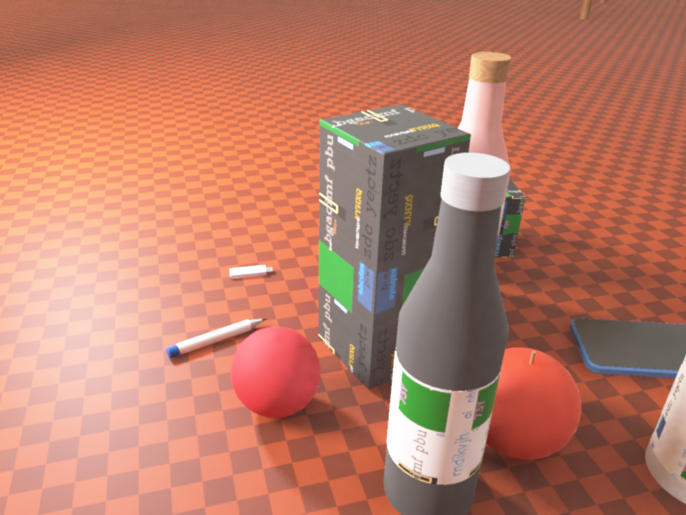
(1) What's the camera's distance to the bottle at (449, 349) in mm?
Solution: Close to 310 mm.
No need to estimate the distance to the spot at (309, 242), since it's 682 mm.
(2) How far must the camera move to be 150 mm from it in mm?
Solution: It works out to 532 mm.
